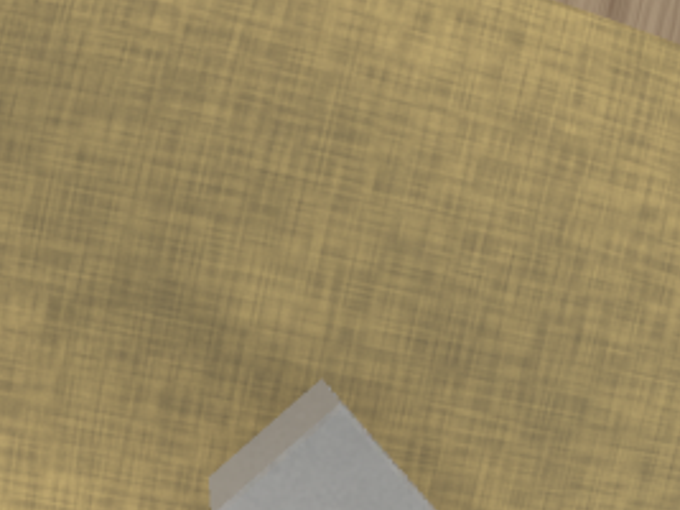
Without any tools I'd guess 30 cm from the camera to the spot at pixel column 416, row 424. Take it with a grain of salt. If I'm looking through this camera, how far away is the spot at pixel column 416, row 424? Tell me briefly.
Looks like 30.4 cm.

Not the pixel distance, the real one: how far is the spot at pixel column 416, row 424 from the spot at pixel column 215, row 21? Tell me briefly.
~13.7 cm

